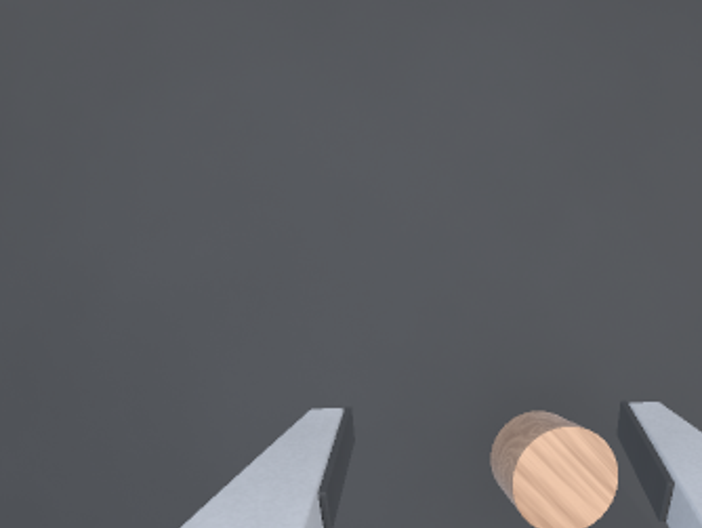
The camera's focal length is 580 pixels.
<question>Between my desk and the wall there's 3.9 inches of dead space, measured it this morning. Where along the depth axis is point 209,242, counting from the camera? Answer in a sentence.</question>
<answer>In camera coordinates, point 209,242 has a depth of 6.2 inches.</answer>
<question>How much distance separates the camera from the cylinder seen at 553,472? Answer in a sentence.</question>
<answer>Relative to the camera, the cylinder seen at 553,472 sits at a depth of 4.6 inches.</answer>
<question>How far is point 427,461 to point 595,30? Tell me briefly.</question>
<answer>Straight-line distance, point 427,461 to point 595,30: 5.4 inches.</answer>
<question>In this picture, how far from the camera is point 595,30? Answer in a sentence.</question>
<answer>The range from the camera to point 595,30 is 6.3 inches.</answer>
